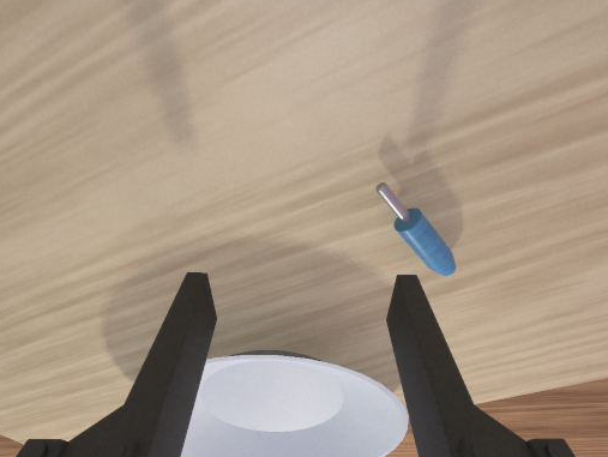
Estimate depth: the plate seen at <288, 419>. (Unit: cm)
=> 21.6
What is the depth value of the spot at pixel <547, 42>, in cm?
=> 9.3
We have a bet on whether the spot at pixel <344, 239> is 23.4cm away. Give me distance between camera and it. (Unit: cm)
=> 13.4
